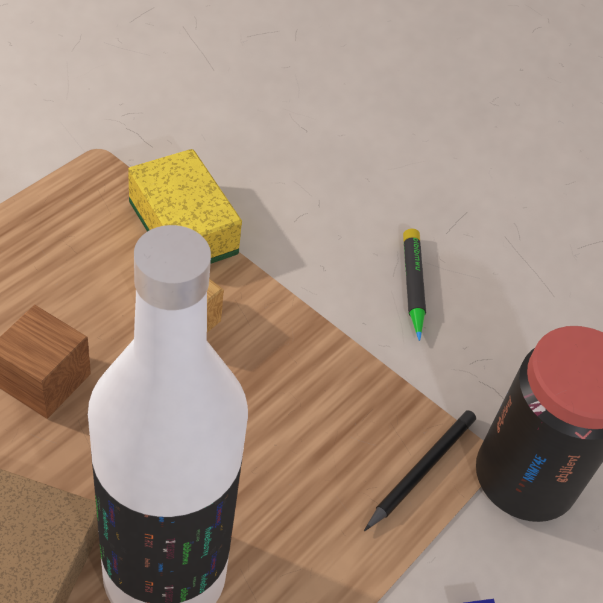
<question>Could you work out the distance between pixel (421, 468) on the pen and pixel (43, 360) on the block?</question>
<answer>0.261 meters.</answer>
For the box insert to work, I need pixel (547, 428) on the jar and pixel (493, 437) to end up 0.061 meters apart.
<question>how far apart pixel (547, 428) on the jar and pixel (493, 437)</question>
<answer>0.066 meters.</answer>
